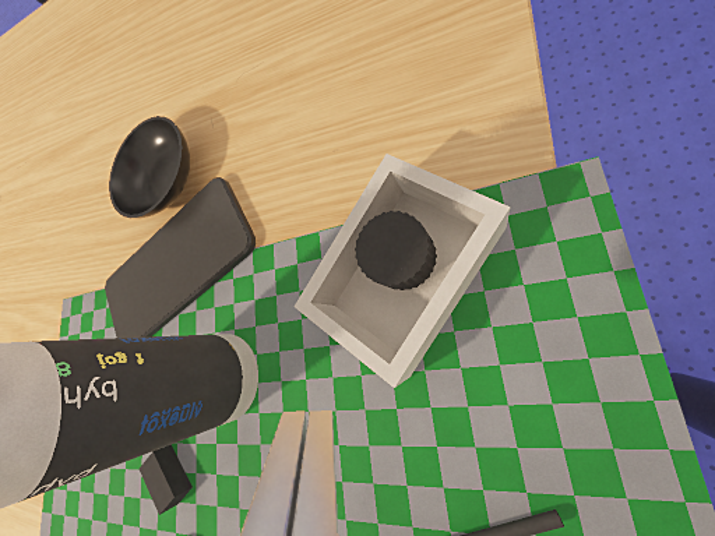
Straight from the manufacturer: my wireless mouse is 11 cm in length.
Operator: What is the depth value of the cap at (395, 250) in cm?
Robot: Approx. 15.7 centimetres.
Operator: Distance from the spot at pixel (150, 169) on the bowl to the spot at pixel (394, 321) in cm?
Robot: Approx. 27.5 centimetres.
